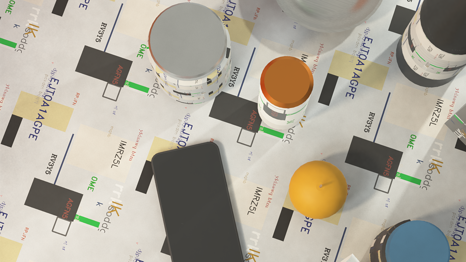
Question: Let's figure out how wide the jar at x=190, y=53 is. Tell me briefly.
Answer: 3.3 in wide.

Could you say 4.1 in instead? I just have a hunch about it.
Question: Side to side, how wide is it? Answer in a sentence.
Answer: It measures about 3.3 in.

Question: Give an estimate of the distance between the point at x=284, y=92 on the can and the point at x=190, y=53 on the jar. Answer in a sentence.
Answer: It comes to 4.1 in.

